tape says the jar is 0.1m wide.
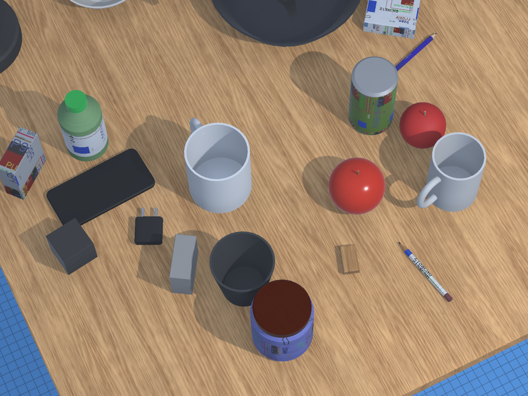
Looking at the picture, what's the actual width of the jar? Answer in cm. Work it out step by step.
True span ≈ 10.0 cm (from the question)
So the width is 10.0 cm.
